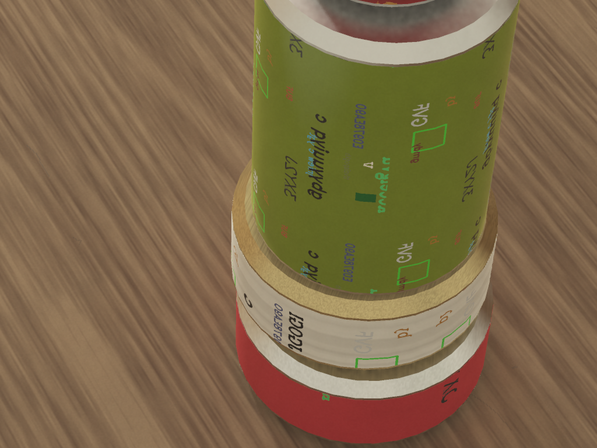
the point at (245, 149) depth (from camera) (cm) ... 76
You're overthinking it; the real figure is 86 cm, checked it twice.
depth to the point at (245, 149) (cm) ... 86
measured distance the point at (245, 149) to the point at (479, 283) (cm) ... 16
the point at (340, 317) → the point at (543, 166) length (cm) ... 18
